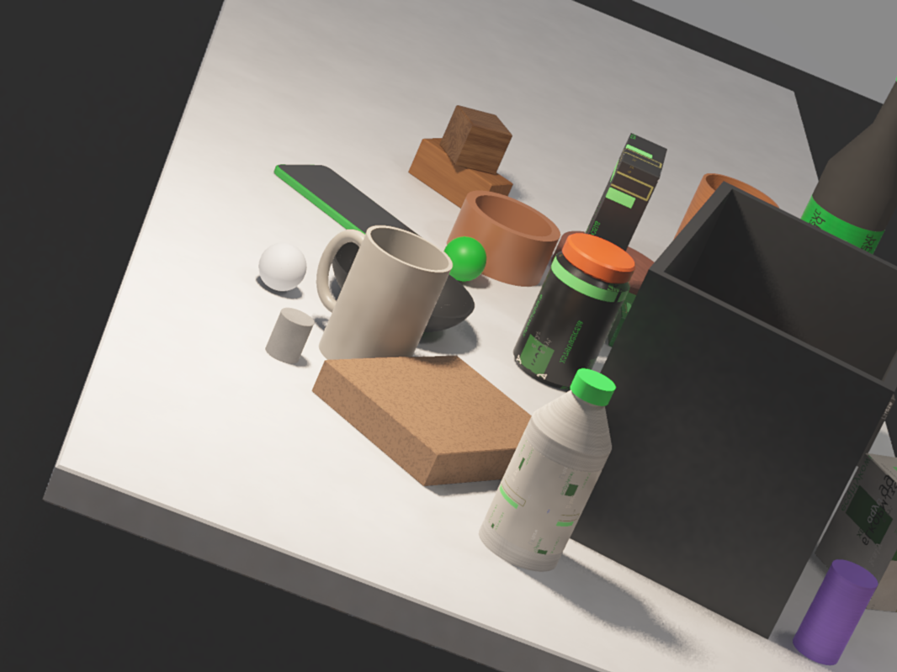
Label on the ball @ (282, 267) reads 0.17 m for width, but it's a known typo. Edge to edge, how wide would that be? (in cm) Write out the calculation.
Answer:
Distance from the camera ≈ 240.7 cm
Edges: (265, 250), (299, 283)
Span in the image = √((299 − 265)² + (283 − 250)²) = 47 px
Focal length ≈ 2940 px
Actual span = distance from the camera × span in the image ÷ focal length = 240.7 × 47 ÷ 2940 = 3.8 cm
